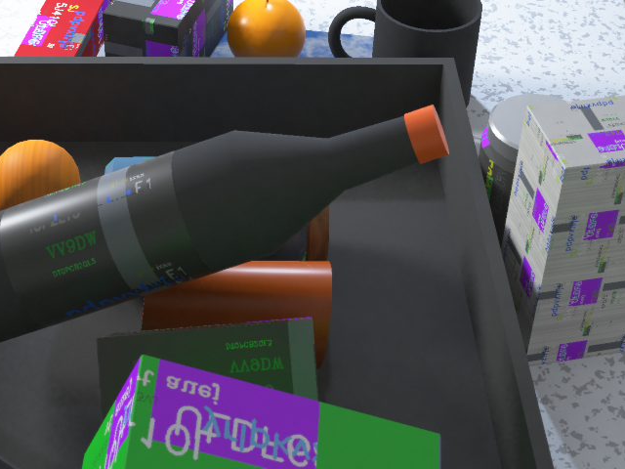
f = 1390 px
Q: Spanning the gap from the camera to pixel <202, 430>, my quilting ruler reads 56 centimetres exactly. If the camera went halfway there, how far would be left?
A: 28 centimetres
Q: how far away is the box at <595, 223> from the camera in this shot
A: About 76.4 centimetres
